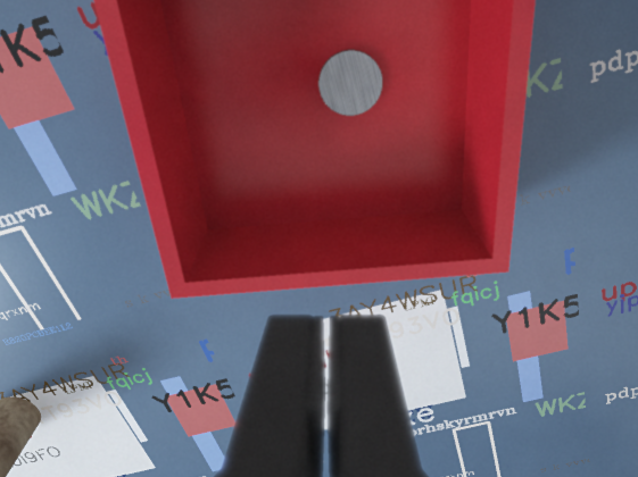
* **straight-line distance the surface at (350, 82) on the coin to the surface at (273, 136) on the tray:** 0.03 m
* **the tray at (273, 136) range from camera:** 0.18 m
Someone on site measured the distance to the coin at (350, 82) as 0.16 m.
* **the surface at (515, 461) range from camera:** 0.25 m
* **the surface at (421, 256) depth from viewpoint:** 0.16 m
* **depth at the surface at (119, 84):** 0.13 m
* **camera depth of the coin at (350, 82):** 0.16 m
